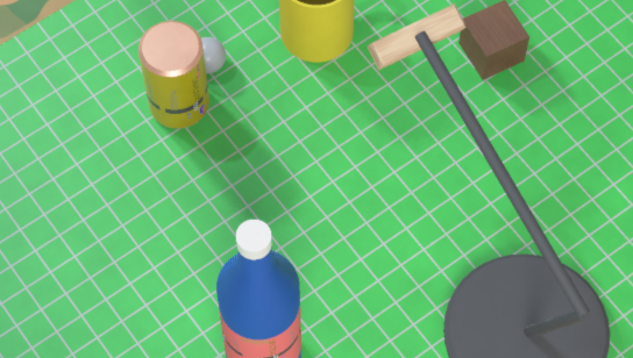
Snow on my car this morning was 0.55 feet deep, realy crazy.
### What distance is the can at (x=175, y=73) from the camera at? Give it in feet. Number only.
5.6

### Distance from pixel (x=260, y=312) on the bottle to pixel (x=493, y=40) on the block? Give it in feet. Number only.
1.5

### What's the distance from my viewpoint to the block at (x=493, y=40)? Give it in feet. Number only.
5.9

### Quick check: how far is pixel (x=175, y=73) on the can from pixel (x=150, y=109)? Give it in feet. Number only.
0.4

